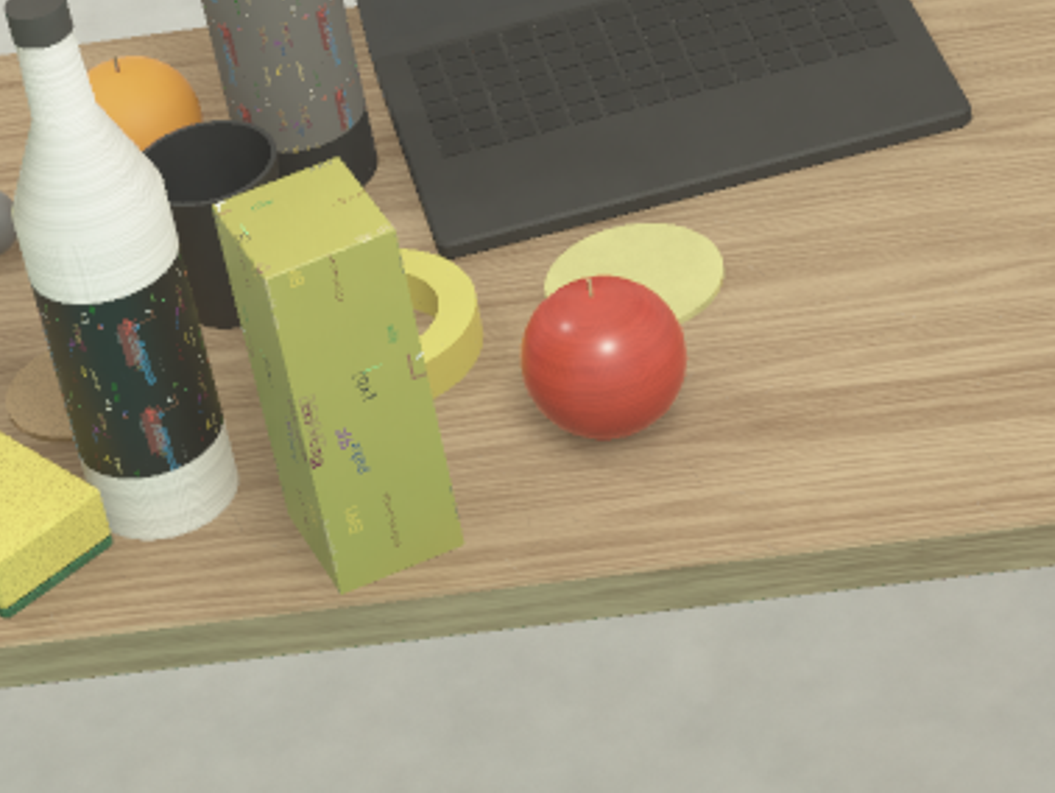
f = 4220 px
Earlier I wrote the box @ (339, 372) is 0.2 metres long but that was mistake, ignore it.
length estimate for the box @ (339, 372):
0.21 metres
